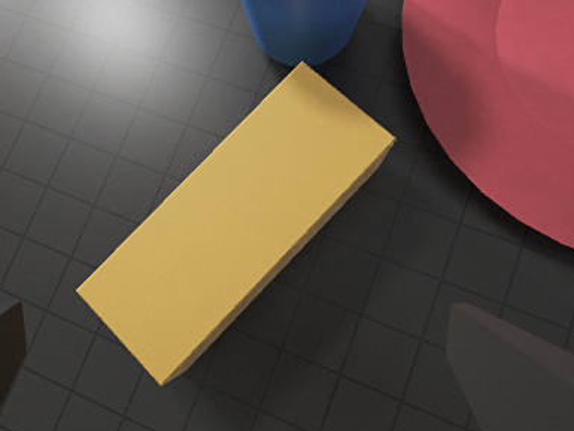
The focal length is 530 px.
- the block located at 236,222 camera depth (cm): 23
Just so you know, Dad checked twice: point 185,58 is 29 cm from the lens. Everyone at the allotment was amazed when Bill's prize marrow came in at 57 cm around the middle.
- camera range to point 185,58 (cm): 29
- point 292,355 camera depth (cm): 27
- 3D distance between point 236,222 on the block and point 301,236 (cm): 3
